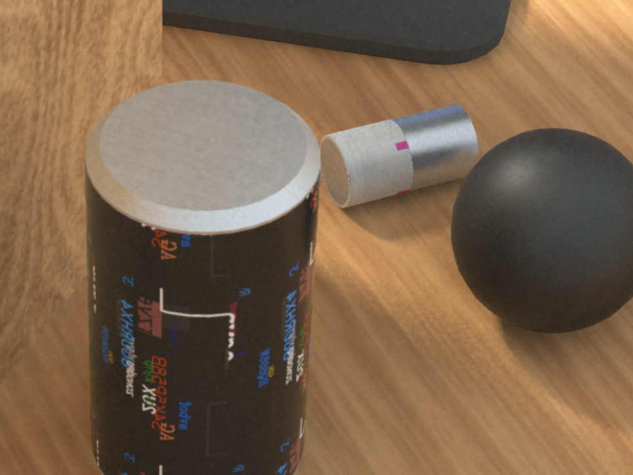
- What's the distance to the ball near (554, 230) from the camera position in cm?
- 75.7cm
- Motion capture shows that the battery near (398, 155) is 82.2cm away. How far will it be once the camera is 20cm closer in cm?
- 62.2cm
